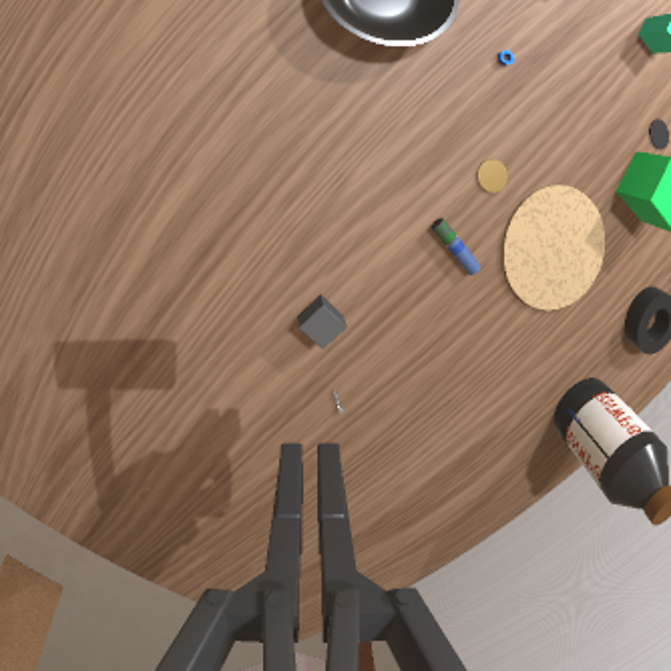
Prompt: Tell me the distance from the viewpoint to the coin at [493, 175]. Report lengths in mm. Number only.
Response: 253

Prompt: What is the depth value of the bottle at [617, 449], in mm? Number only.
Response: 264

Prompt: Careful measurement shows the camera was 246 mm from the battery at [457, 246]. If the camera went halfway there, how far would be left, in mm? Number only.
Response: 123

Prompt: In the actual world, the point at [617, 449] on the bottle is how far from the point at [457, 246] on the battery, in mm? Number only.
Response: 186

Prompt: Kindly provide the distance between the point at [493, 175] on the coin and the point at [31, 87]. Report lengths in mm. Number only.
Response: 292

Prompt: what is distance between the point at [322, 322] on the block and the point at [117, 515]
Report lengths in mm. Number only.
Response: 272

